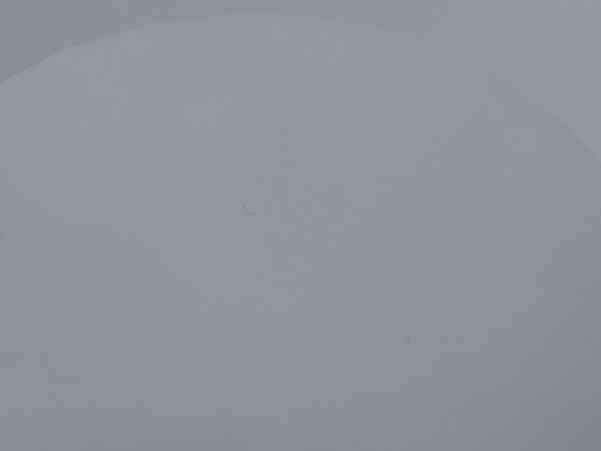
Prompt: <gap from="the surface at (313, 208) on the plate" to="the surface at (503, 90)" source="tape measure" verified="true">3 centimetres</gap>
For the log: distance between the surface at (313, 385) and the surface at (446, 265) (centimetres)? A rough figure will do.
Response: 3 centimetres

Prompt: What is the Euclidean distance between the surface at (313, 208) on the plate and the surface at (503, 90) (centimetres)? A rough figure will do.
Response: 3 centimetres

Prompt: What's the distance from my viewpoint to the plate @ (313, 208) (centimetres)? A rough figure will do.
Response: 9 centimetres

